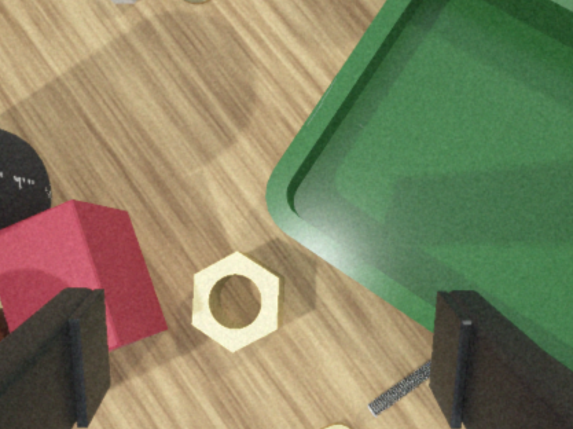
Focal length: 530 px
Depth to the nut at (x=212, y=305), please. Estimated at 204 millimetres.
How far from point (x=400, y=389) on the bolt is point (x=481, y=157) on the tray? 92 millimetres or so.
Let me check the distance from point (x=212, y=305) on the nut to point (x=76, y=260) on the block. I'd say 53 millimetres.
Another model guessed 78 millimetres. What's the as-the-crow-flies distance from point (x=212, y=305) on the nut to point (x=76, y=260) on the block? ~53 millimetres
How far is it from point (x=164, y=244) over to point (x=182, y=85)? Roughly 67 millimetres.
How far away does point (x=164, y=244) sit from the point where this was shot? 222 millimetres or so.
